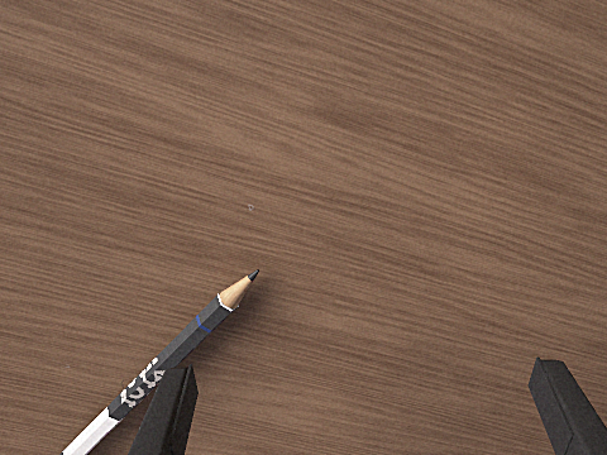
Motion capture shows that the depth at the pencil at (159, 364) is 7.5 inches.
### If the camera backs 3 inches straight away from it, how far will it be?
10.5 inches

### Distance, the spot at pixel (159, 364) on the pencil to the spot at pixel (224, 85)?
about 4 inches

